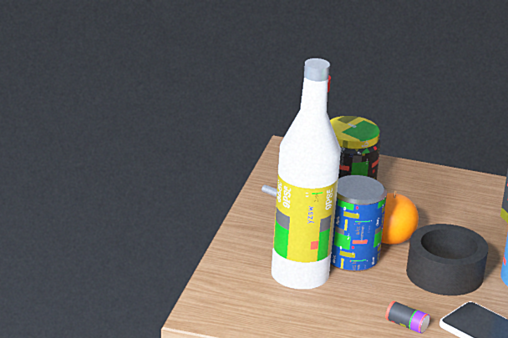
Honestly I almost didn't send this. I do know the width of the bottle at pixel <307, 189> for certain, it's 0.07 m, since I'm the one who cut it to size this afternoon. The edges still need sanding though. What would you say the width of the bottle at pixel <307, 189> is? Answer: 0.07 m.
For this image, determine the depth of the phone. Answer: 1.79 m.
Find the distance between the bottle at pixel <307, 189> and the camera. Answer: 1.77 m.
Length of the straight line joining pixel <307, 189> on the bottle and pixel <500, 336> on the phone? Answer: 0.29 m.
